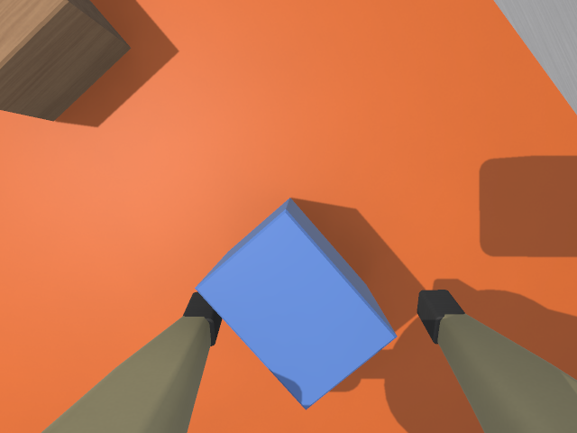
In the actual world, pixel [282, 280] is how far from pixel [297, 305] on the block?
around 8 mm
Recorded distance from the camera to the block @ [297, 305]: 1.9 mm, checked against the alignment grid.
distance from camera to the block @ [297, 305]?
About 105 mm, going by the photo. Is 1.9 mm a typo?
